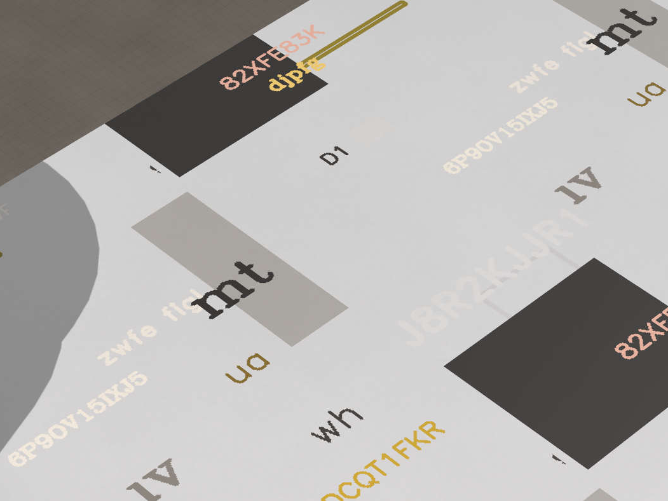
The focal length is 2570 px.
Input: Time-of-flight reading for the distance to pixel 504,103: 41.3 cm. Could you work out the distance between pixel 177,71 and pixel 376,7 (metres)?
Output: 1.144 metres.
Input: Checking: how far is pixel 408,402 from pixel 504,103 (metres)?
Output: 0.068 metres.
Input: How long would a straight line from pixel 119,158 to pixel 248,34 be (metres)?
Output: 1.194 metres.
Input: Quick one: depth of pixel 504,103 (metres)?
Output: 0.413 metres.
